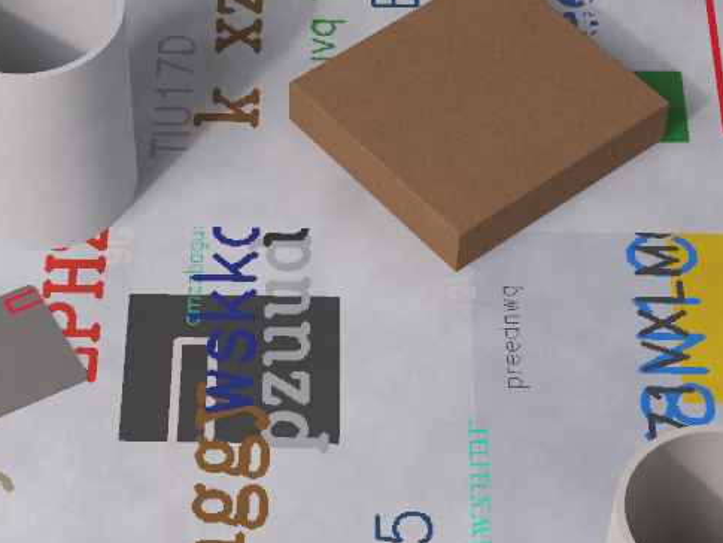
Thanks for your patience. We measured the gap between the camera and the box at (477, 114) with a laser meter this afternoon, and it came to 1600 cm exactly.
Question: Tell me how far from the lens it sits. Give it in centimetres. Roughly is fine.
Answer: About 98 cm, going by the photo. Is 1600 cm a typo?

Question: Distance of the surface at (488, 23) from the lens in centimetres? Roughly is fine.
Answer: ~101 cm

